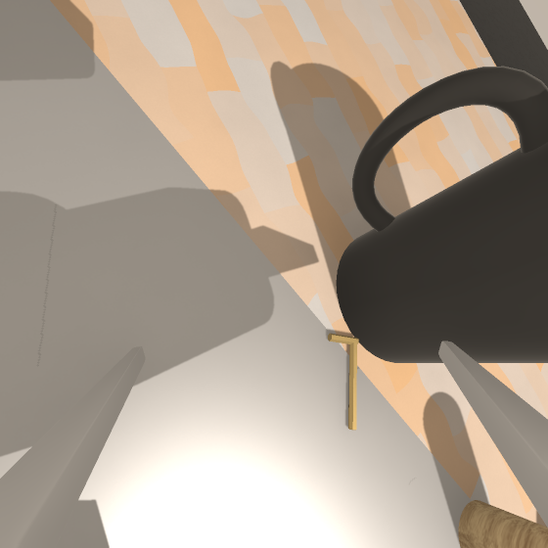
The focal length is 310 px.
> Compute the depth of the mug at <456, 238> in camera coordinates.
I'd estimate 10.2 cm.
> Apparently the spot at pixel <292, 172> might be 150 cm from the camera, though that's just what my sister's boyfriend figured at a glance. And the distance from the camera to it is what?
The spot at pixel <292, 172> sits about 16.8 cm away.
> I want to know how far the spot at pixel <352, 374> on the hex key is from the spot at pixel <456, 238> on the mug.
About 7.9 cm.
